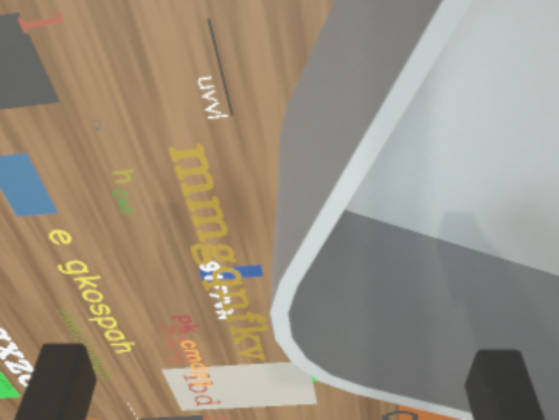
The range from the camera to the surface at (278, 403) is 28 cm.
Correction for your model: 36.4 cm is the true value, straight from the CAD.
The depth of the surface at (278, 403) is 36.4 cm.
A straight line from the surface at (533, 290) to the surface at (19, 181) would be 22.5 cm long.
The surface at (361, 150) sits 12.8 cm from the camera.
